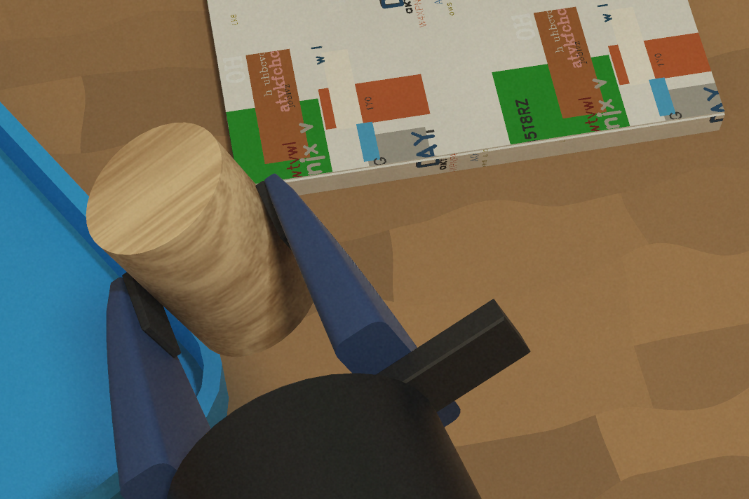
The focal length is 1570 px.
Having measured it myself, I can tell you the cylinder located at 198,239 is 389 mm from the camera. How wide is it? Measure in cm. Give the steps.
Distance from the camera ≈ 38.9 cm (from the question)
Opposite edges: (151, 294), (256, 190)
Size in pixels = √((256 − 151)² + (294 − 190)²) = 148 px
Actual size = distance from the camera × size in pixels ÷ focal length = 38.9 × 148 ÷ 1570 = 3.7 cm
